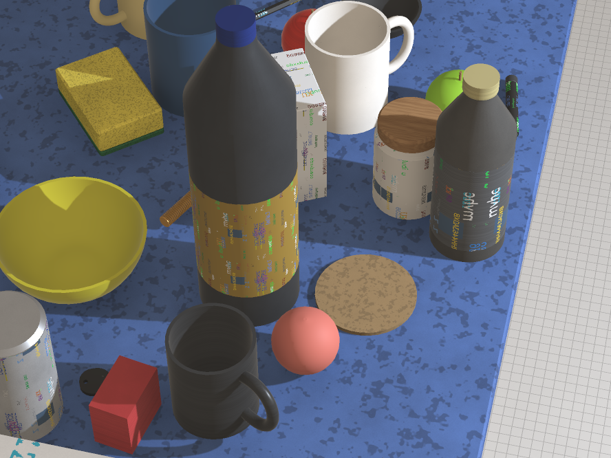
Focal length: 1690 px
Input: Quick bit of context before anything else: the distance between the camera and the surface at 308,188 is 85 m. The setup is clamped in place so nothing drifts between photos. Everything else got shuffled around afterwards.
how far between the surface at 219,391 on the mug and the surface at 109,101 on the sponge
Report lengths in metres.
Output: Roughly 0.38 m.
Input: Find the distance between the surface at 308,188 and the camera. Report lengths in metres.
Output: I think there's been a mix-up: it looks like 1.53 m, not 85 m.
